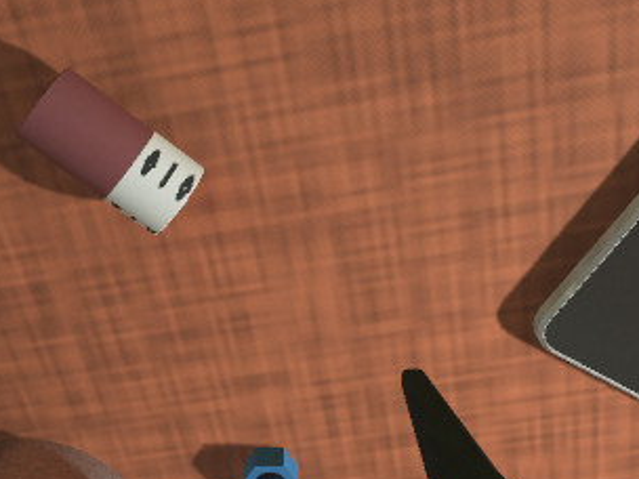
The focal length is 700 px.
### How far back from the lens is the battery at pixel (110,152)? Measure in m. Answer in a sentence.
Along the camera's viewing axis, the battery at pixel (110,152) is 0.195 metres out.

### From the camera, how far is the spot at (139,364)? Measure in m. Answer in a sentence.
The distance between the lens and the spot at (139,364) is 0.258 metres.

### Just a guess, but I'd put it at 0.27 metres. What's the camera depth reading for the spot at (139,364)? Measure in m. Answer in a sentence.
The scene depth at the spot at (139,364) is 0.258 metres.

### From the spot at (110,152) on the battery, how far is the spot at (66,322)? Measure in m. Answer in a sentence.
The segment joining the spot at (110,152) on the battery and the spot at (66,322) has a length of 0.084 metres.

